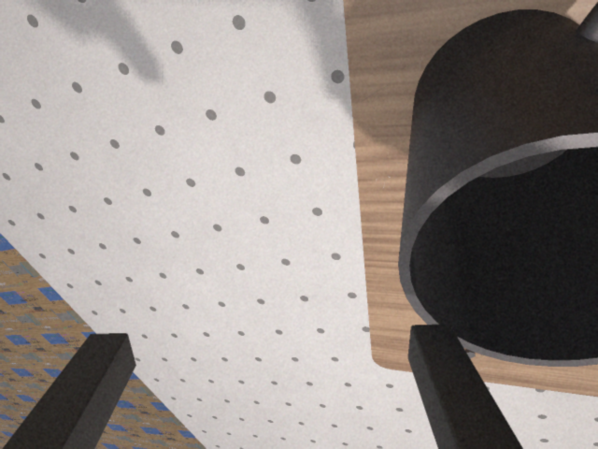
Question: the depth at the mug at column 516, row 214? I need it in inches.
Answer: 6.8

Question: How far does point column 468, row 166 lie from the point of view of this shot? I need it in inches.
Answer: 3.5

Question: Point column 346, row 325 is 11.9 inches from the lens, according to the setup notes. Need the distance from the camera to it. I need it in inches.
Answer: 11.9

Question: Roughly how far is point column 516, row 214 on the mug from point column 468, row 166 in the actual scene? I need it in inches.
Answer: 3.9

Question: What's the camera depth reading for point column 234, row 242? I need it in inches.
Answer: 10.9

